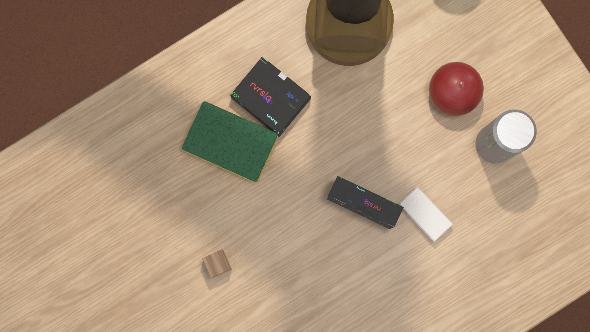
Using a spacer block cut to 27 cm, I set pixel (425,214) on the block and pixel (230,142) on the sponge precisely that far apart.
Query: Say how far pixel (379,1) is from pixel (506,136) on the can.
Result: Roughly 22 cm.
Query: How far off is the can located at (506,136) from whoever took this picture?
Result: Roughly 125 cm.
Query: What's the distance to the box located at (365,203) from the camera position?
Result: Roughly 131 cm.
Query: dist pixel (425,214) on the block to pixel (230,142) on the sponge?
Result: 27 cm.
